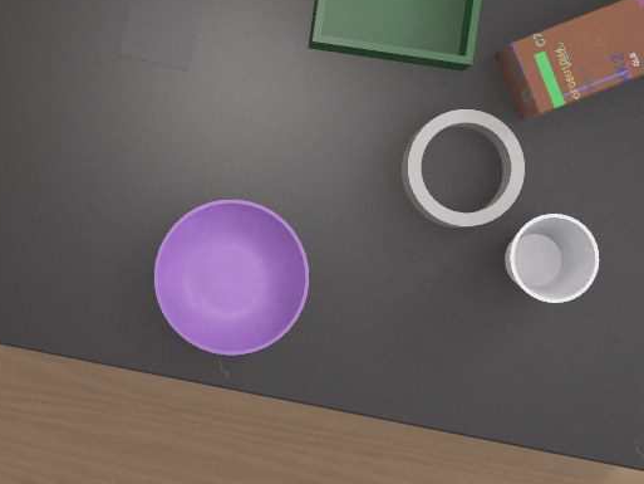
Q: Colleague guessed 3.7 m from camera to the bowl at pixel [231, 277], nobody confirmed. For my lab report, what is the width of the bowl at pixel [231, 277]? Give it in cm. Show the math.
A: Distance from the camera: about 203.7 cm
Edges: (155, 277), (308, 277)
Size in the image = 308 - 155 = 153 px
Focal length: about 2410 px
Real size = distance from the camera * size in the image / focal length = 203.7 * 153 / 2410 = 12.9 cm
